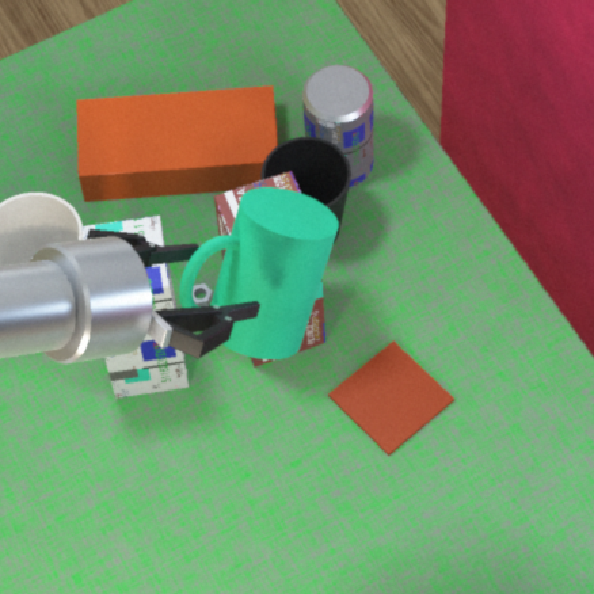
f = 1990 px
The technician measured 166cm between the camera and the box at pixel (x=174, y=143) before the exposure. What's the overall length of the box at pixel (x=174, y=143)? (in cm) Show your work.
Depth = 166.0 cm (given)
Opposite edges: (78, 151), (275, 136)
Size in the image = sqrt((275 - 78)**2 + (151 - 136)**2) = 198 px
Real size = depth * size in the image / focal length = 166.0 * 198 / 1990 = 16.5 cm
